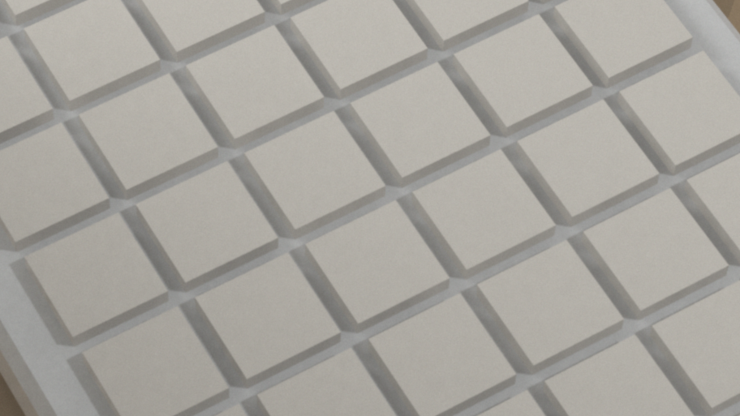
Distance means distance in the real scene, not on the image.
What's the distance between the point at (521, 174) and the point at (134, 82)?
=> 6.3 centimeters
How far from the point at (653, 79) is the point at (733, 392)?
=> 5.7 centimeters
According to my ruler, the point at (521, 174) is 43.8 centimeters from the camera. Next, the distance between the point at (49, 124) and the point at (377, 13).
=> 5.5 centimeters
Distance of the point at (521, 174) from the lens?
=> 43.8 centimeters
